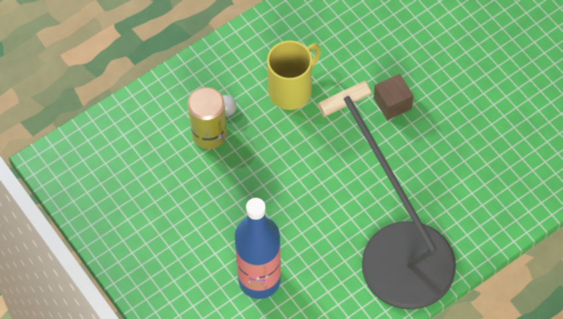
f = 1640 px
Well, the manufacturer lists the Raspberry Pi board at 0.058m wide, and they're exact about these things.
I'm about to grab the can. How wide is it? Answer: Roughly 0.06m.
